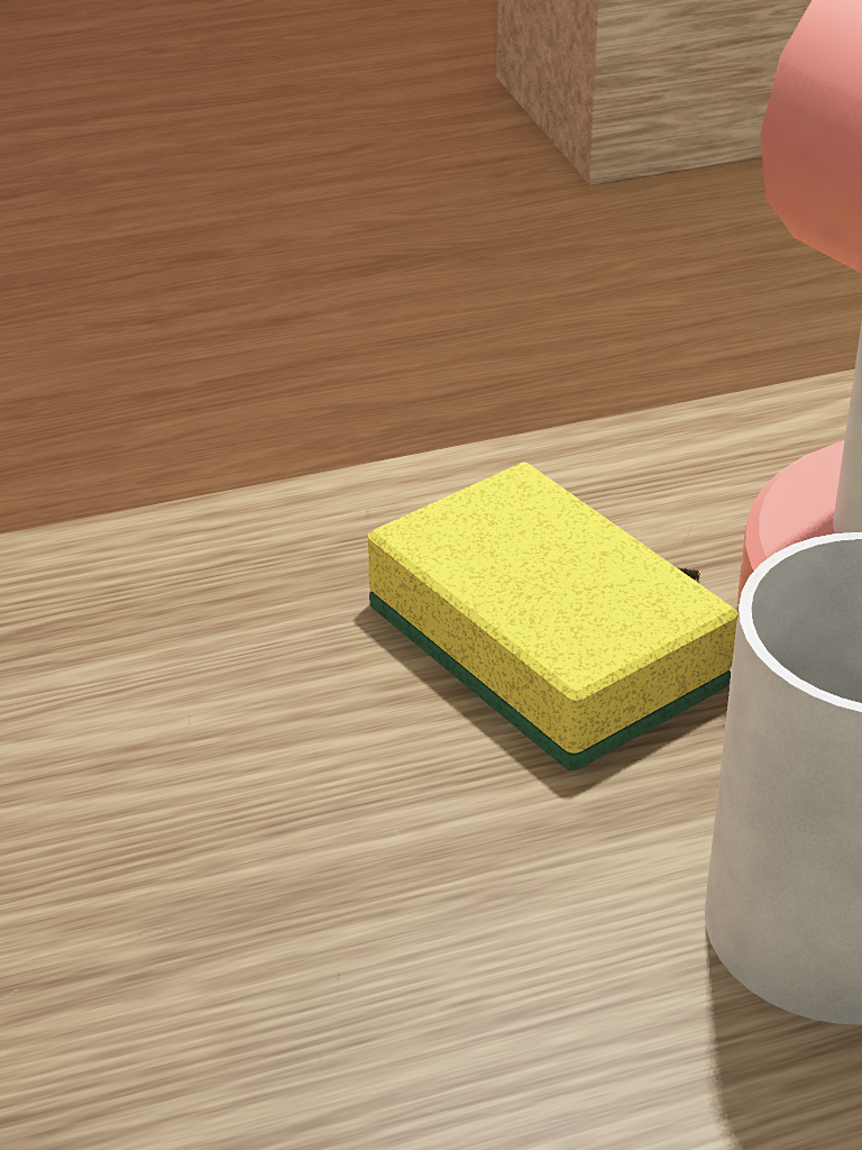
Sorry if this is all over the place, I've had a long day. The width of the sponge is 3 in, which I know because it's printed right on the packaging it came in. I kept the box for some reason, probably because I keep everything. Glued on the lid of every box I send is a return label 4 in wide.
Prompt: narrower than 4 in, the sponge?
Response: Yes.

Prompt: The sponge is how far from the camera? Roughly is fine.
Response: 26 in.

